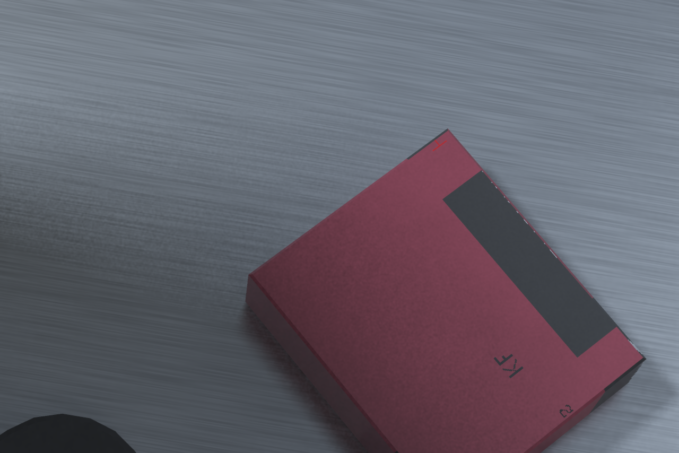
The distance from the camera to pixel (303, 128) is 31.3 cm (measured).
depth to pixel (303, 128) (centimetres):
31.3
